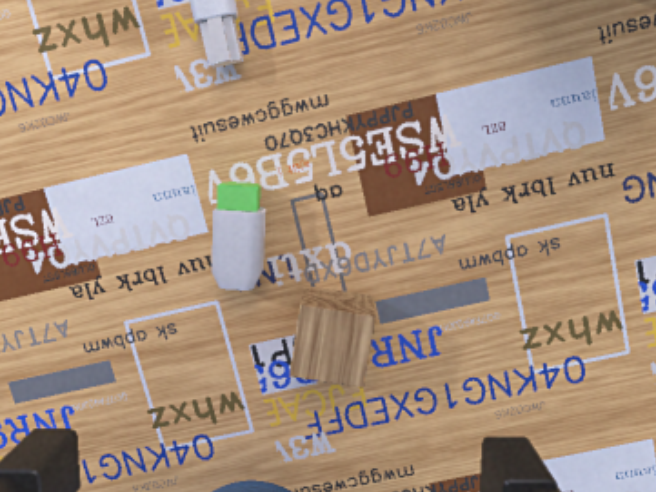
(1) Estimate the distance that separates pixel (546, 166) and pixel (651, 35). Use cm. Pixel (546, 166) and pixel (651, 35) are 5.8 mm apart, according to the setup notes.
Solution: 5.8 mm can't be right. It looks like about 5.8 cm.
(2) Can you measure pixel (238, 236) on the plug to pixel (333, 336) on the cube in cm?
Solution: ~4.8 cm
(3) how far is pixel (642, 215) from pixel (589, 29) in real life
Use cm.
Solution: ~7.1 cm
